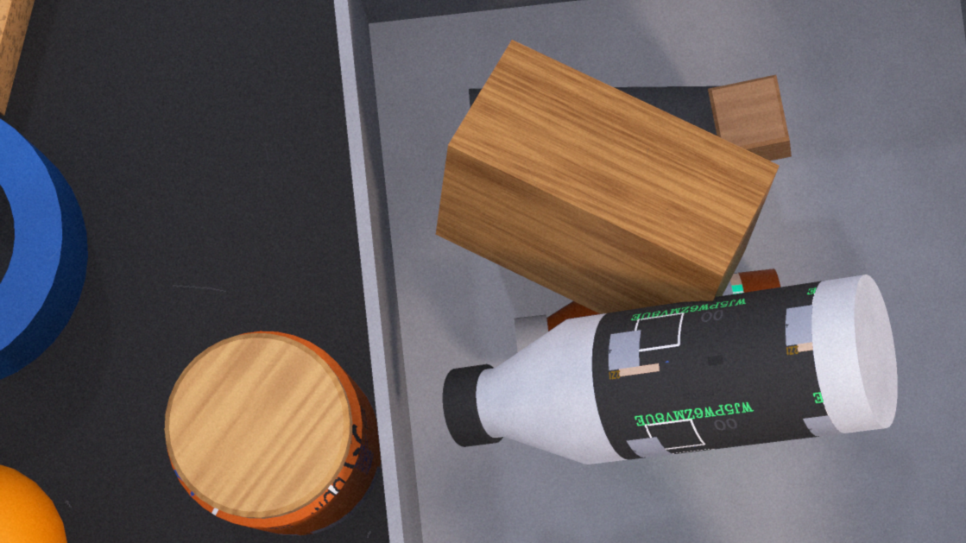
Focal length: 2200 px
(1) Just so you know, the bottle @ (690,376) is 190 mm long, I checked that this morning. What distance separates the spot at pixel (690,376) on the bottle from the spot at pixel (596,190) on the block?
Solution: 84 mm
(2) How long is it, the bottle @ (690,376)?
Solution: 190 mm
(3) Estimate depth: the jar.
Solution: 895 mm
